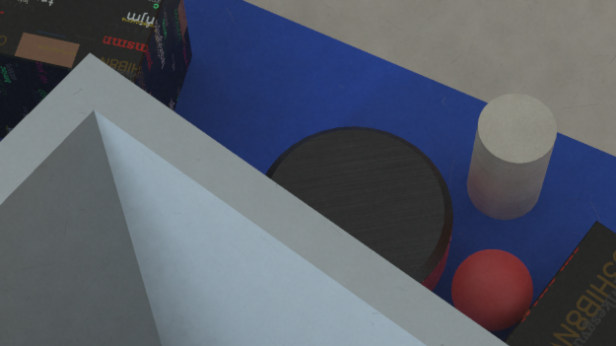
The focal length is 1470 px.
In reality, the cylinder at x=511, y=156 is 3.2cm wide.
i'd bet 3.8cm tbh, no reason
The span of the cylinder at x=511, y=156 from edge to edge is 3.2cm.
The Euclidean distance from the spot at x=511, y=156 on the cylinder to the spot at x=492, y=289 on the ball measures 5.6cm.
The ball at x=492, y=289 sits 61.6cm from the camera.
